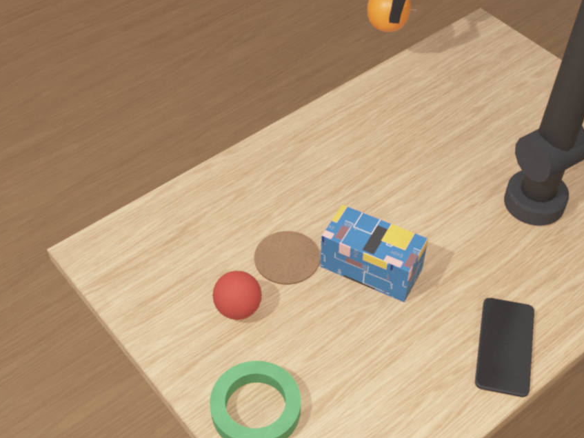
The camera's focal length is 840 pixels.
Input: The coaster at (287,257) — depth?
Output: About 48 inches from the camera.
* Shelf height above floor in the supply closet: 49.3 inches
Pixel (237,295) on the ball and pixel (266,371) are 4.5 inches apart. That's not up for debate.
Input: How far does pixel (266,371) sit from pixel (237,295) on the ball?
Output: No need to estimate: it's 4.5 inches.
